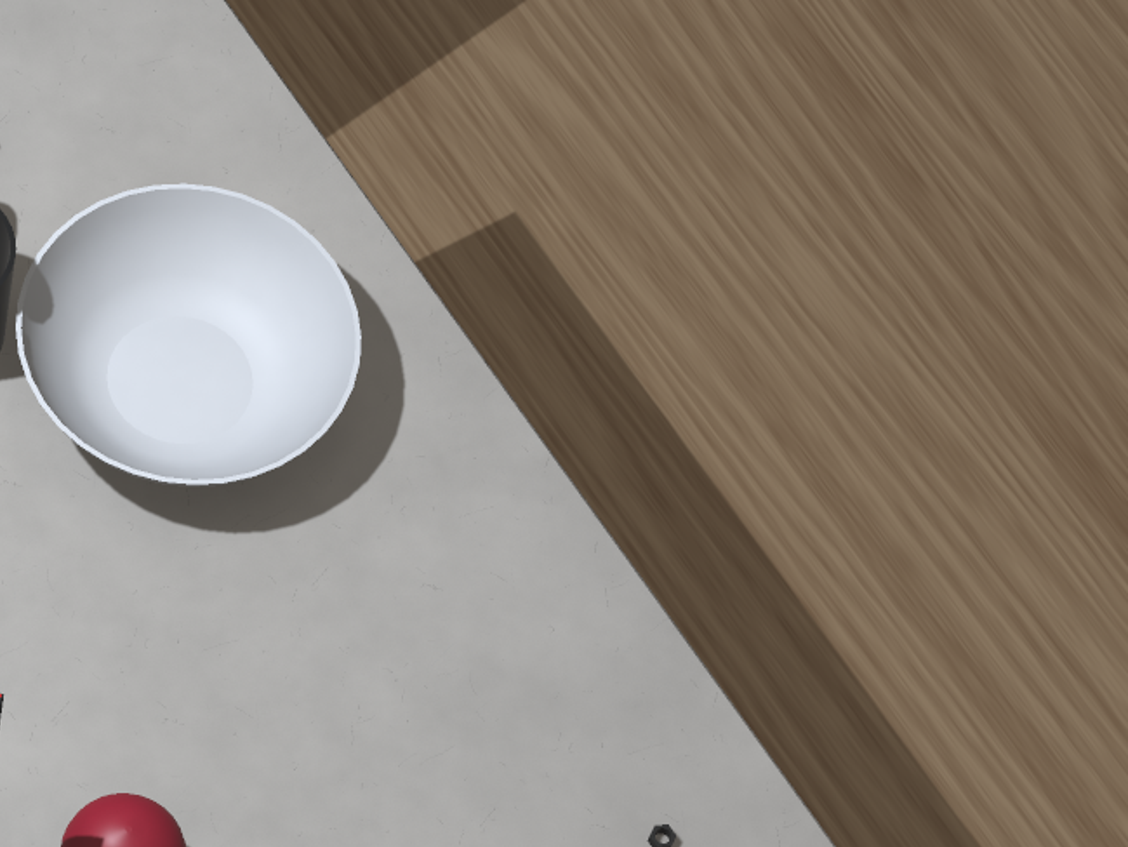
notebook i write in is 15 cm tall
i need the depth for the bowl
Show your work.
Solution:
True span ≈ 18.8 cm
Edges: (16, 335), (360, 335)
Apparent span = 360 − 16 = 344 px
Focal length ≈ 6050 px
Depth = focal length × true span / apparent span = 6050 × 18.8 / 344 = 330.6 cm
